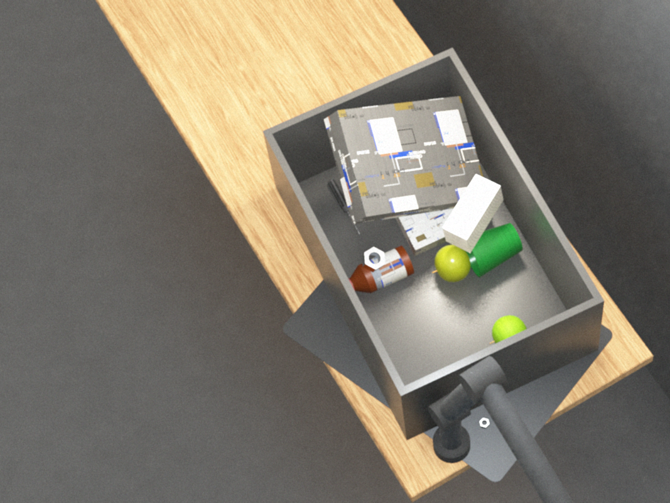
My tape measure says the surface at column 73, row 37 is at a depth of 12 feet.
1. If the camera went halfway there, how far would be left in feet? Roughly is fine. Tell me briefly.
Going by the figure you gave, it's 6 feet.
